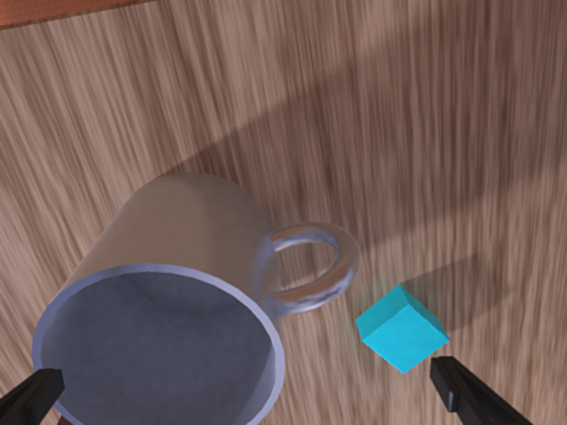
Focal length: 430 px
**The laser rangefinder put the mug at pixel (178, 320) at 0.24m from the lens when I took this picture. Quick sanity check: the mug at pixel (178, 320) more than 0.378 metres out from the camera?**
no

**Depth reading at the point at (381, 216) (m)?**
It's 0.231 metres away.

